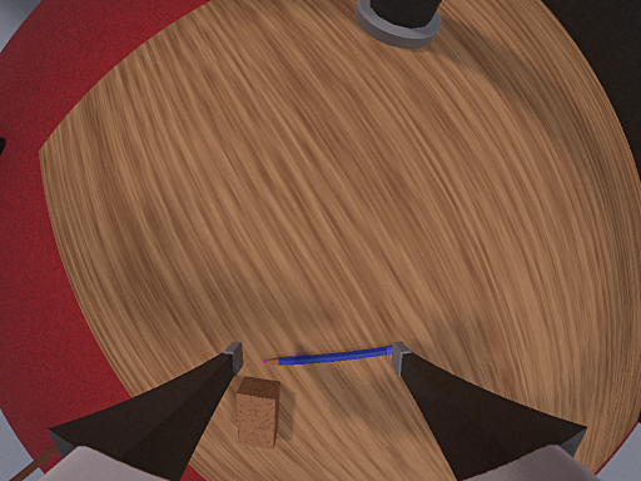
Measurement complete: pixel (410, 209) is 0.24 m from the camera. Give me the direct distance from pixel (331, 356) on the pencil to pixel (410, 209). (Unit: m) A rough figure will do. 0.16
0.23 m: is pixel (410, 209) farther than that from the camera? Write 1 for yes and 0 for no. 1
